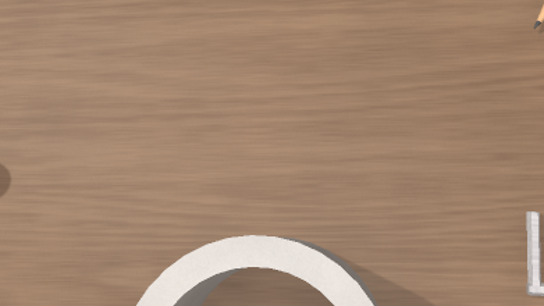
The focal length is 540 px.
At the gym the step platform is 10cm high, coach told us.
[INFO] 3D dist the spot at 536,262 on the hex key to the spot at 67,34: 24cm
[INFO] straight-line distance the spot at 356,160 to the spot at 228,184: 6cm
